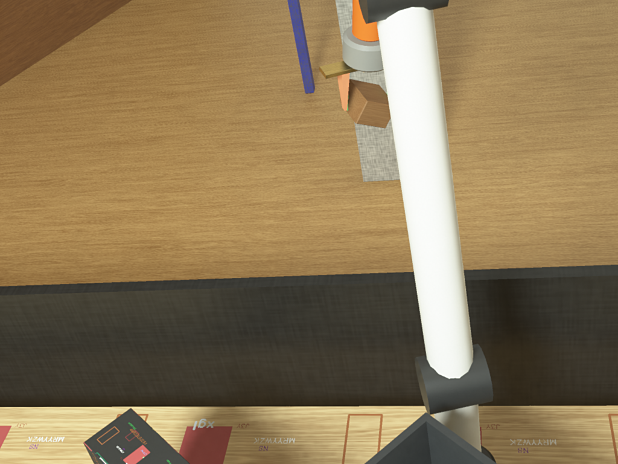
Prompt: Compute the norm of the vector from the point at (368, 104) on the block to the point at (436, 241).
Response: 37.4 centimeters

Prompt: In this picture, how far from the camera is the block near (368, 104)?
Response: 112.4 centimeters

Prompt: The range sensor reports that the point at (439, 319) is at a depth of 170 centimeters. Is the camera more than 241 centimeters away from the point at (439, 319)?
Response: No

